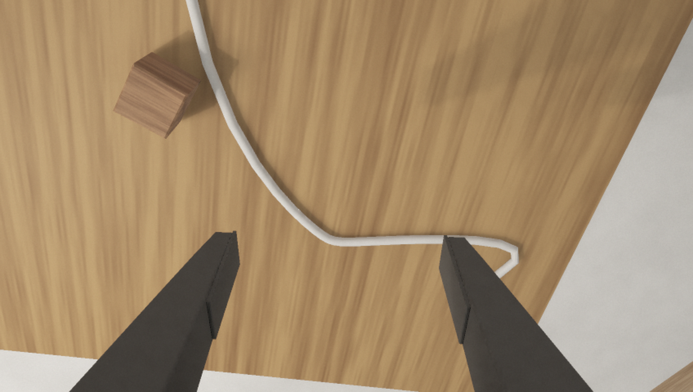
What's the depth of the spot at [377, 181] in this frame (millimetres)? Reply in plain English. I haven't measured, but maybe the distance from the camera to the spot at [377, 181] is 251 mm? The camera sees the spot at [377, 181] at a depth of 219 mm.
